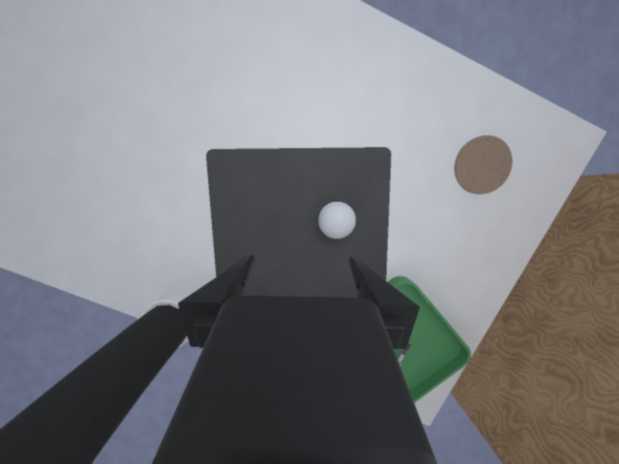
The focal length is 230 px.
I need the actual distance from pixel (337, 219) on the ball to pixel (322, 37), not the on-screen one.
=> About 10.7 inches.
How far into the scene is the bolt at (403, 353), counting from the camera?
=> About 16.2 inches.
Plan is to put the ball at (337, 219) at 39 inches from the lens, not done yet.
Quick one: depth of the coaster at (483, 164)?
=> About 14.5 inches.
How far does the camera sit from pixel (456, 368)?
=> About 16 inches.
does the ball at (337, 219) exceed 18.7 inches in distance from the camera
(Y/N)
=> N.
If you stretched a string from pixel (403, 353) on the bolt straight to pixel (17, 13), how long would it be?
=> About 31.1 inches.
